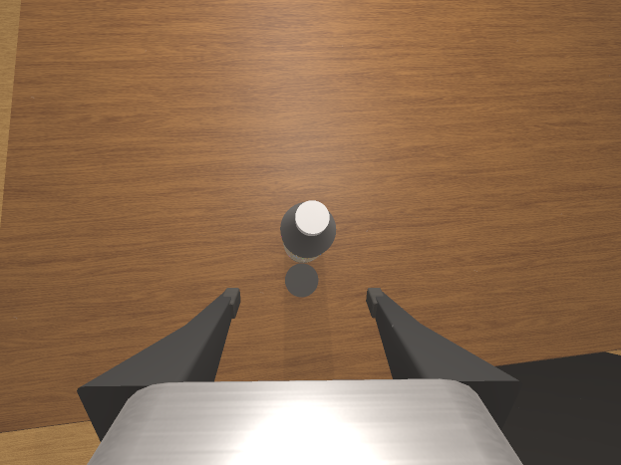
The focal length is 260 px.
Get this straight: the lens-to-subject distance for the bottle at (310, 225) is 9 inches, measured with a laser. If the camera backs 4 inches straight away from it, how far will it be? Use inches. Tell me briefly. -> That comes to 13 inches.
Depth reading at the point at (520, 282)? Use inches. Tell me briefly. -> That's 17.2 inches.
